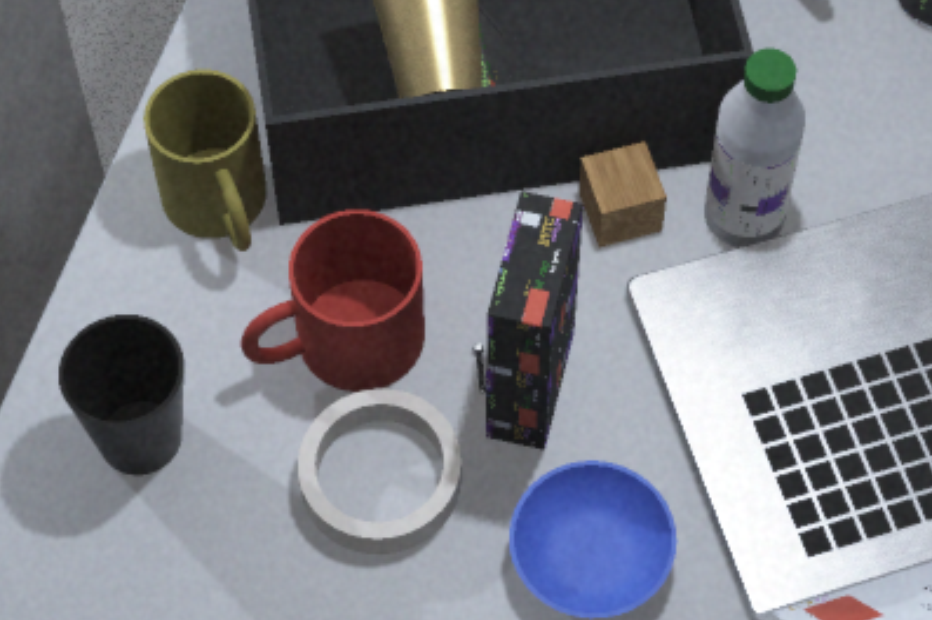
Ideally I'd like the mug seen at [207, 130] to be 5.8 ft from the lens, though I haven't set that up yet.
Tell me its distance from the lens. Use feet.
5
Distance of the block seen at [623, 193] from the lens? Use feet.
4.9
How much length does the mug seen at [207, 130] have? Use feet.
0.3
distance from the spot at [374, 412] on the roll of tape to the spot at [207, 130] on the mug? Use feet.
0.7
